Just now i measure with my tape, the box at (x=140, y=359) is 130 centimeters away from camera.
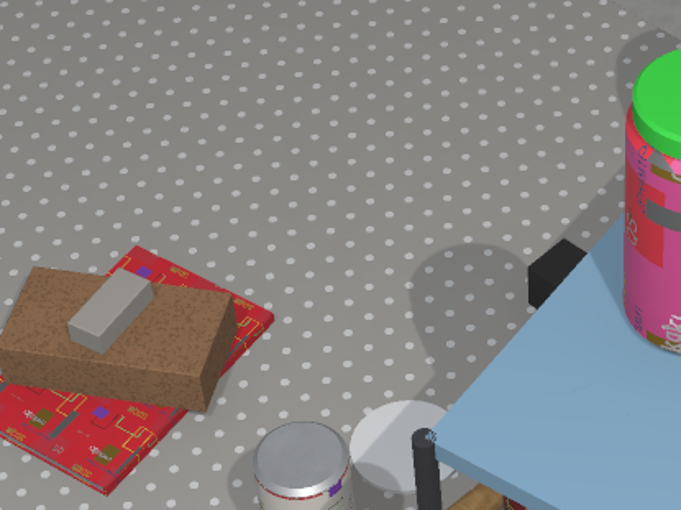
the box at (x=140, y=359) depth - 130 centimeters
